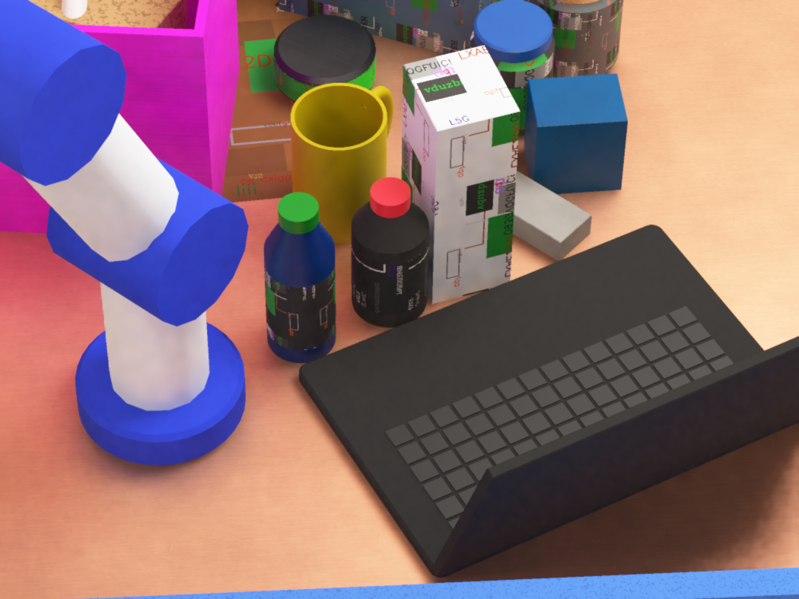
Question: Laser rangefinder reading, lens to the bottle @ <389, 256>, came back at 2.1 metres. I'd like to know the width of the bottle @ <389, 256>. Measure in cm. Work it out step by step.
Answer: Depth ≈ 210.0 cm, as given
Edge pixels: (351, 252), (428, 252)
Size in pixels = 428 - 351 = 77 px
Focal length ≈ 2780 px
Real size = depth × size in pixels / focal length = 210.0 × 77 / 2780 = 5.8 cm
